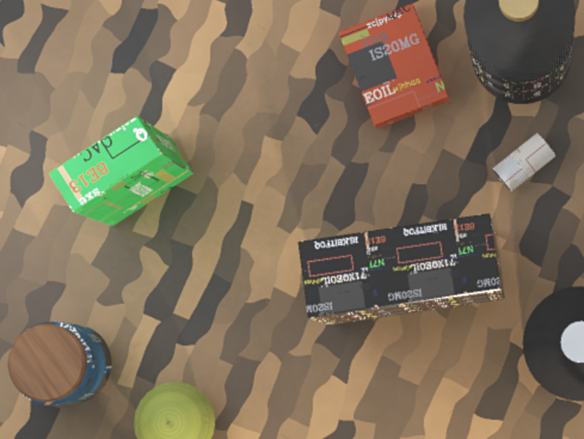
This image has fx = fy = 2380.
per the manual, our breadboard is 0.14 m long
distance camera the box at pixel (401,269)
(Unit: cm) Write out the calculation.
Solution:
Physical size ≈ 15.3 cm
Edges: (304, 284), (498, 255)
Size in pixels = √((498 - 304)² + (284 - 255)²) = 196 px
Distance from the camera = focal length × physical size / size in pixels = 2380 × 15.3 / 196 = 185.8 cm
